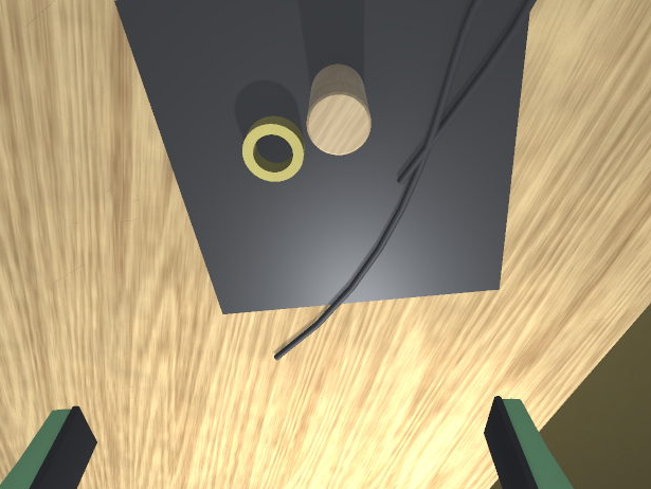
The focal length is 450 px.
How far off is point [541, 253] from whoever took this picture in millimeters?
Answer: 433 mm.
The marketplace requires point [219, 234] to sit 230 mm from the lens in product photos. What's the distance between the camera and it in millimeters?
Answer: 425 mm.
